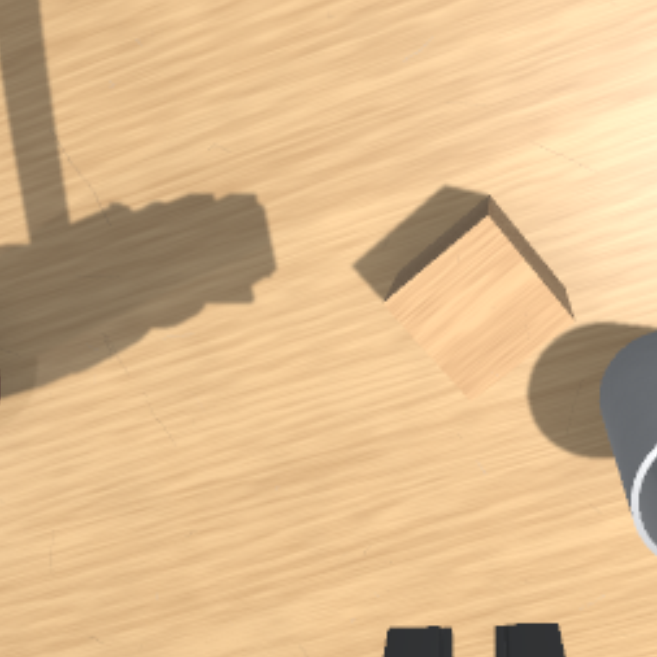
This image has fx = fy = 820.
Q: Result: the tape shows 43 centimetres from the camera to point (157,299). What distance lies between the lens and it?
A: 43 centimetres
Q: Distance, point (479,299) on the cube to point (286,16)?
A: 15.1 centimetres
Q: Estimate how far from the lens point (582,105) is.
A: 36.1 centimetres
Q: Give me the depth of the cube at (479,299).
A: 33.8 centimetres
